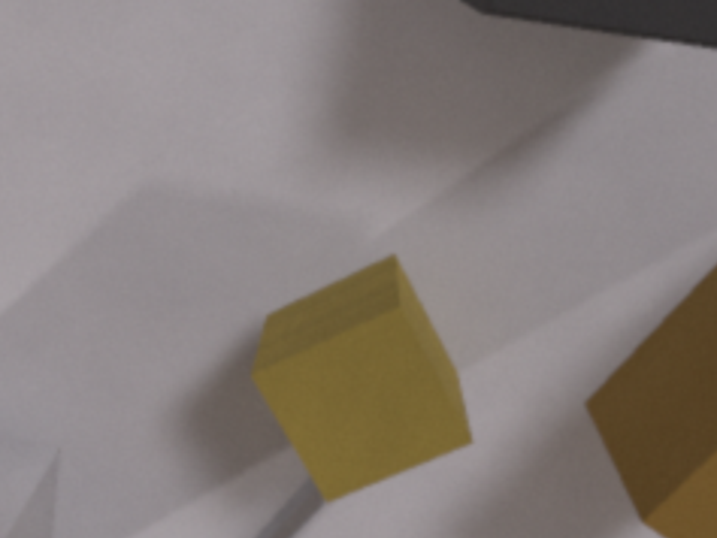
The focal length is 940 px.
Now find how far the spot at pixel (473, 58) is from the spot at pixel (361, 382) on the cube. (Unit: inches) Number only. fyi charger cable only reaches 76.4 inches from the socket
3.2
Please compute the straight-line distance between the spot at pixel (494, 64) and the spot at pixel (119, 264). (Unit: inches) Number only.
4.2
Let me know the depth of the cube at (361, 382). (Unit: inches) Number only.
8.4
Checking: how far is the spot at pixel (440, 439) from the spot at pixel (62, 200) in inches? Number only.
4.5
